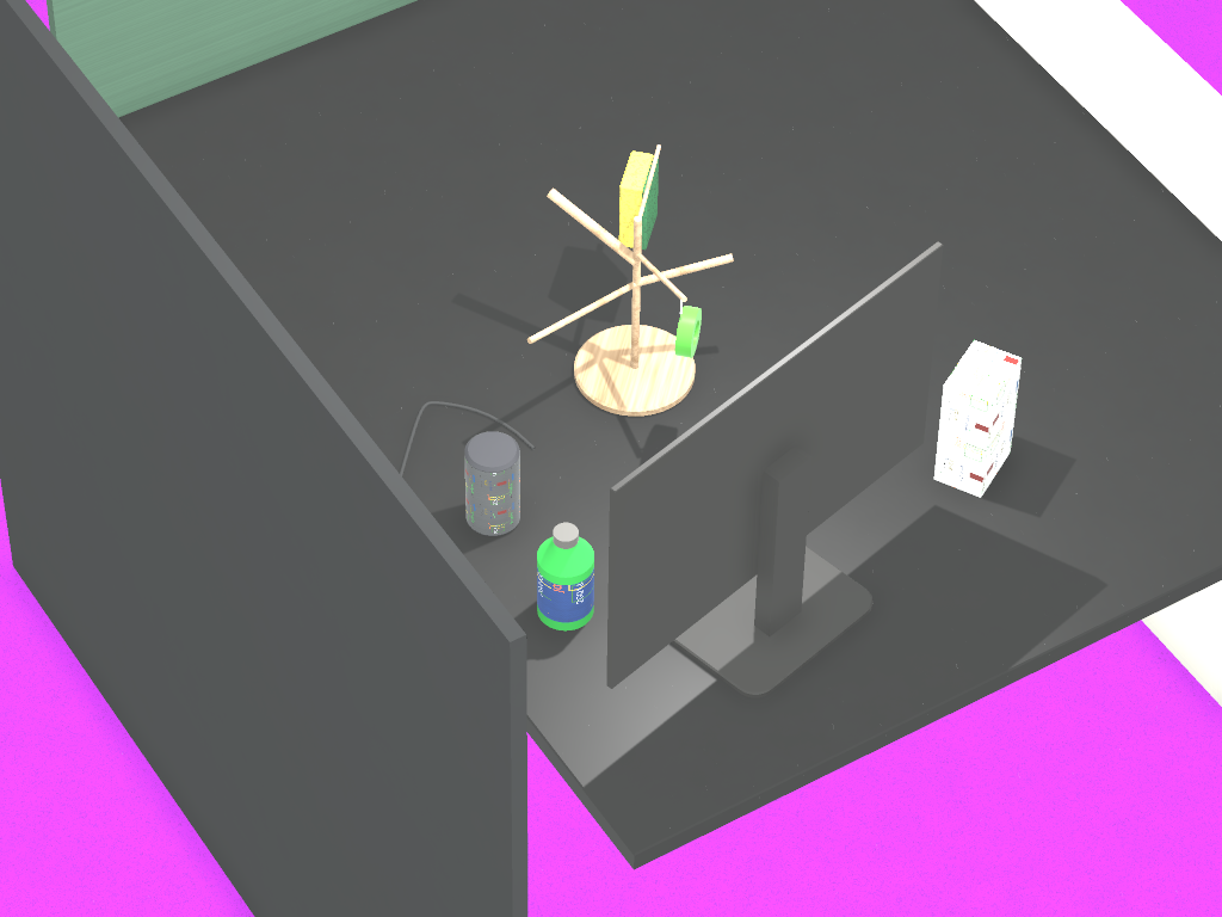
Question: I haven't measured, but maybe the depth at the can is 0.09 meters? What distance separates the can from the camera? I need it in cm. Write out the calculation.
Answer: Real size ≈ 13.2 cm
Opposite edges: (492, 431), (492, 535)
Apparent size = 535 - 431 = 104 px
Focal length ≈ 4060 px
Distance = focal length * real size / apparent size = 4060 * 13.2 / 104 = 515.3 cm
